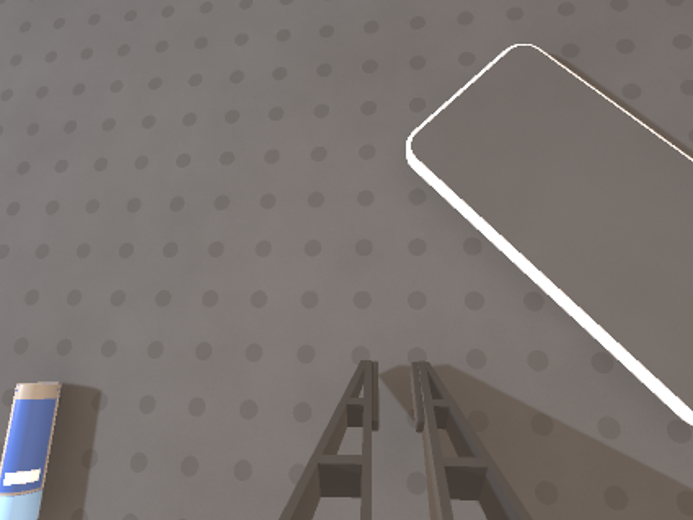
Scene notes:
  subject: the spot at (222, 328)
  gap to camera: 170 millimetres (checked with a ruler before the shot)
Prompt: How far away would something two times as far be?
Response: That would be 340 millimetres.

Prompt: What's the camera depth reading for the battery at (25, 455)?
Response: Depth: 159 millimetres.

